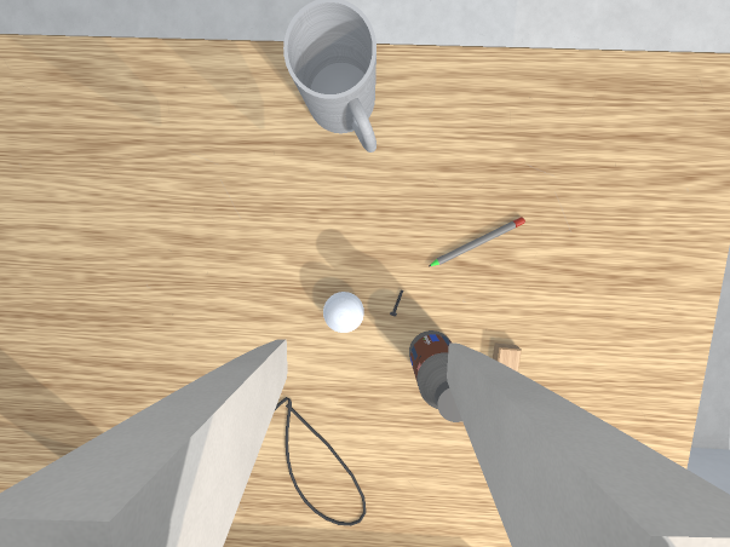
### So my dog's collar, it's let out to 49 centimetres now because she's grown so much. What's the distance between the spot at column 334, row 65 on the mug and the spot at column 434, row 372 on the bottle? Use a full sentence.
The distance from the spot at column 334, row 65 on the mug to the spot at column 434, row 372 on the bottle is 31 centimetres.

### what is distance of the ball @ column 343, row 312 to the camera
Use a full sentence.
Relative to the camera, the ball @ column 343, row 312 sits at a depth of 35 centimetres.

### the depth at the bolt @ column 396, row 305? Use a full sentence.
The distance between the lens and the bolt @ column 396, row 305 is 38 centimetres.

